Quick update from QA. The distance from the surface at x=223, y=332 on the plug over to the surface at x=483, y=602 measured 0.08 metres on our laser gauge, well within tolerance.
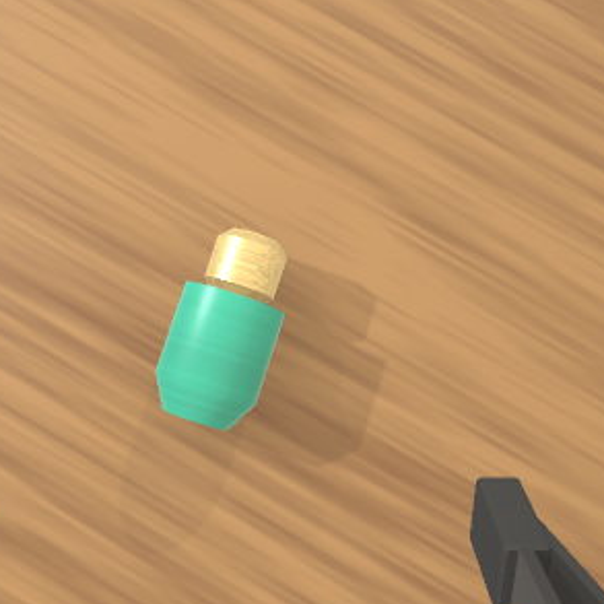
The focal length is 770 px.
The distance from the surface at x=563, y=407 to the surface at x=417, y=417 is 0.03 metres.
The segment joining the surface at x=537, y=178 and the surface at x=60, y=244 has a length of 0.1 metres.
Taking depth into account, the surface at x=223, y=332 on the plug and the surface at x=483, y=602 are 0.08 metres apart.
